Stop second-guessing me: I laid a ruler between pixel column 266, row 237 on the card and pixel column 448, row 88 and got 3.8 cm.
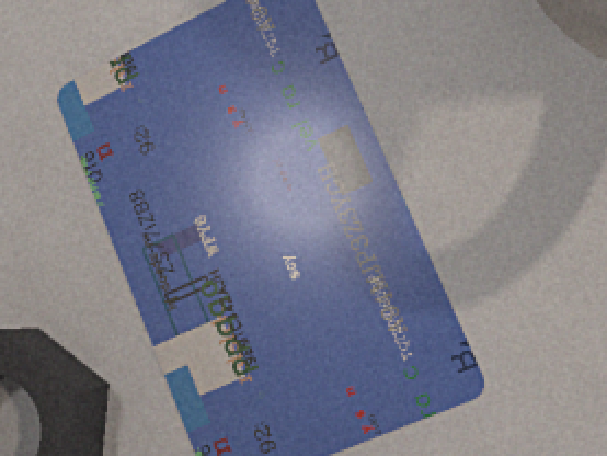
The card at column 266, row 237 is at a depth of 16 cm.
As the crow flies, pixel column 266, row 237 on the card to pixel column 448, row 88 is 3.8 cm.
